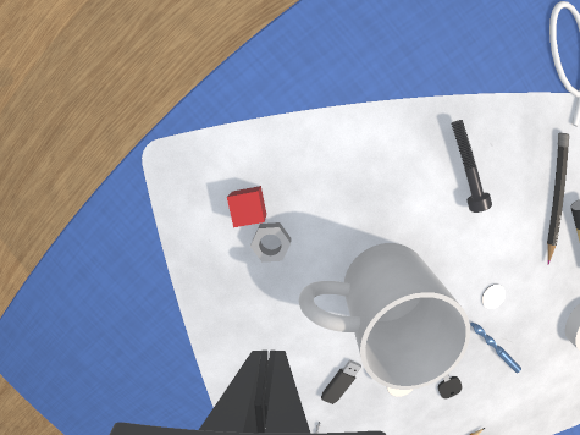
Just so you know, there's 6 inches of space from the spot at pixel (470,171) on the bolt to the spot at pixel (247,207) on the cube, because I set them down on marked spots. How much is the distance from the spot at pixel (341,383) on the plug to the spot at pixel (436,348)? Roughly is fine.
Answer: 4 inches
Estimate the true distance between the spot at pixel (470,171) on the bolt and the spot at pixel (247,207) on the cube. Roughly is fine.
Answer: 6 inches
